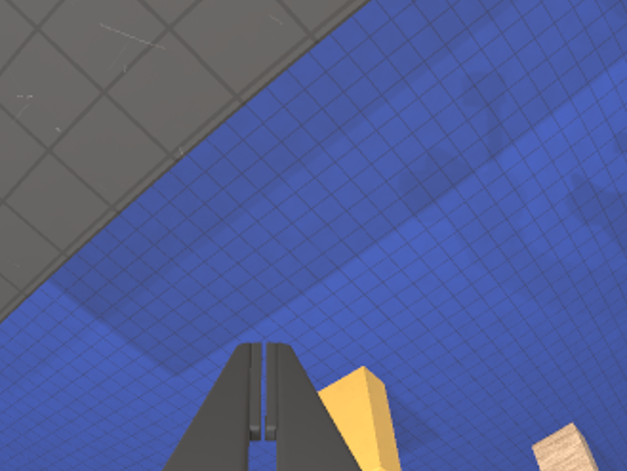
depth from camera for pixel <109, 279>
1.42 m
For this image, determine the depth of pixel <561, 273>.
1.52 m
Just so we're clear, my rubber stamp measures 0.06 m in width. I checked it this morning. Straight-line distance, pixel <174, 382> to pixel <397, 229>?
0.8 m
